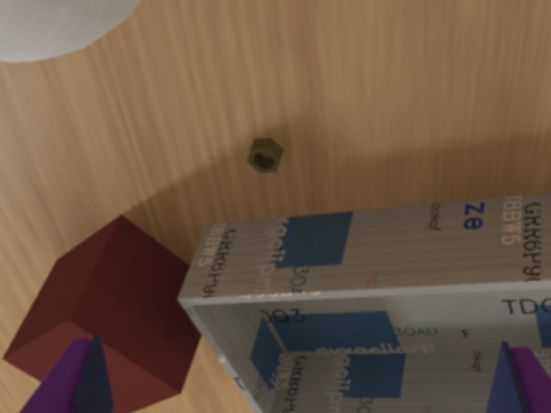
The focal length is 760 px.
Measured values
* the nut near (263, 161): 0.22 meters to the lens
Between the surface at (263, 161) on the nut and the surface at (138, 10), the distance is 0.054 meters.
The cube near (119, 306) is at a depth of 0.24 meters.
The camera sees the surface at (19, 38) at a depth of 0.136 meters.
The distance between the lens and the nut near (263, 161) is 0.22 meters.
